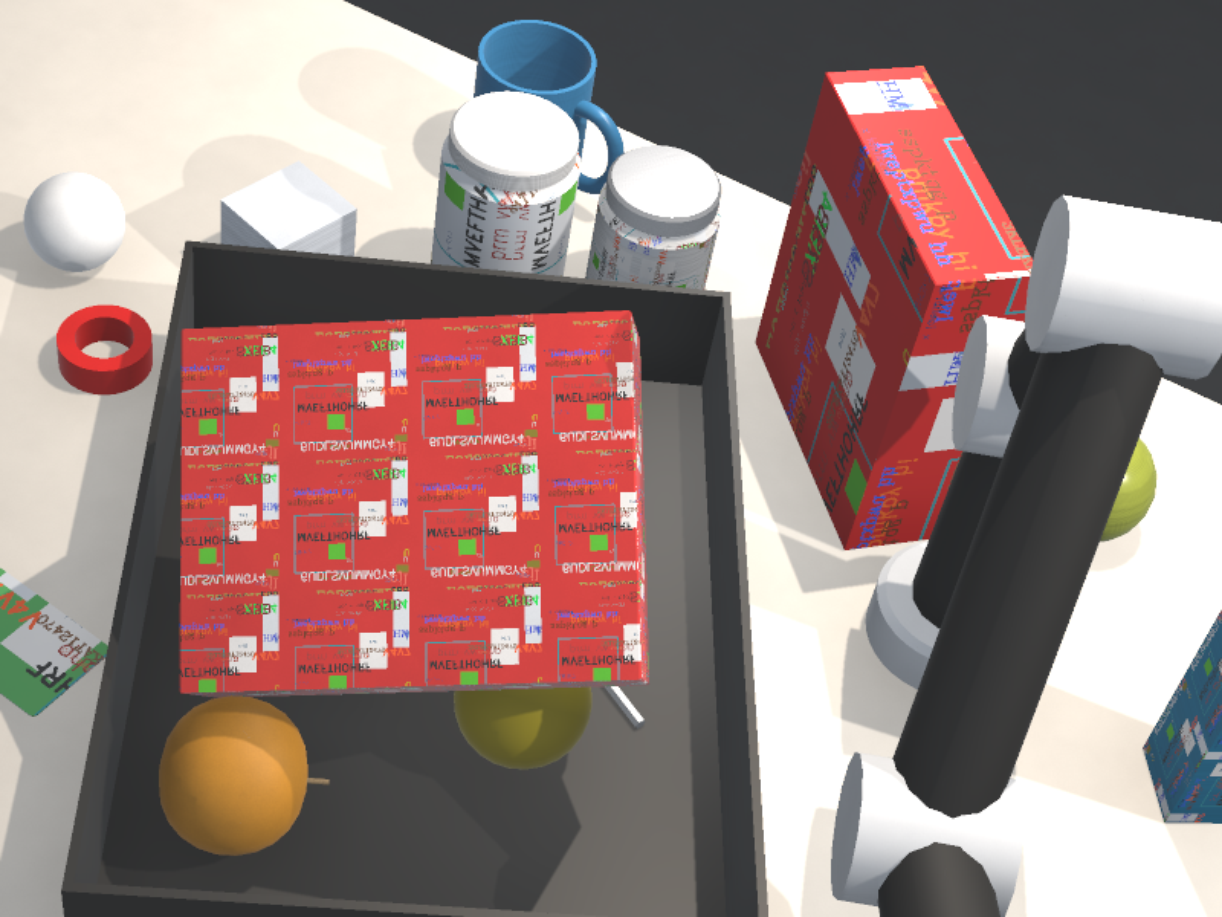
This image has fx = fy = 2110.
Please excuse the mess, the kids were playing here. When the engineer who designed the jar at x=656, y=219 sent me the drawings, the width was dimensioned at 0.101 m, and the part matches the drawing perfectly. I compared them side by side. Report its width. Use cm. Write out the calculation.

Physical span ≈ 10.1 cm (as stated)
No estimate is needed, so the answer is 10.1 cm.
